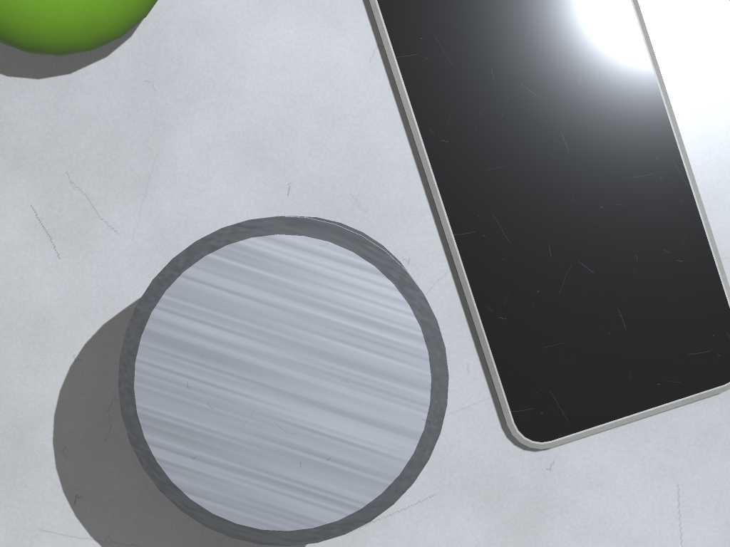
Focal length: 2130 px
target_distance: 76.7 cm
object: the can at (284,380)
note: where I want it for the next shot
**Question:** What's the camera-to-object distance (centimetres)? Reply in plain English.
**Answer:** The camera is 47.3 cm from the can at (284,380).

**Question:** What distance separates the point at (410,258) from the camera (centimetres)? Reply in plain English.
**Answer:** The camera is 58.2 cm from the point at (410,258).

